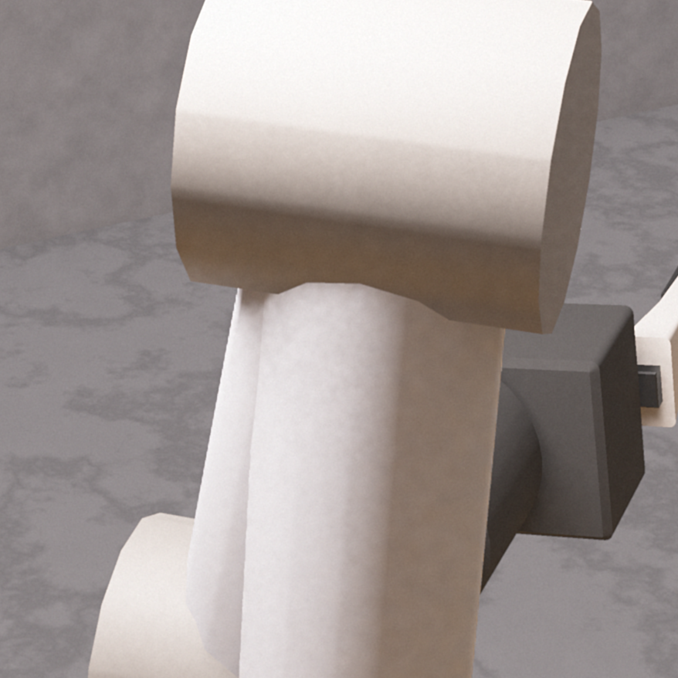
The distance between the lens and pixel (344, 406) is 46.8 cm.
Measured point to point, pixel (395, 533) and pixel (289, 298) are 5.5 cm apart.
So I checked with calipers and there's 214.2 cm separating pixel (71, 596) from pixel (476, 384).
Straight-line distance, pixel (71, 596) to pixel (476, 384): 214.2 cm.
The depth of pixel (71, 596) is 257.2 cm.
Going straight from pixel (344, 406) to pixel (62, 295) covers 281.8 cm.
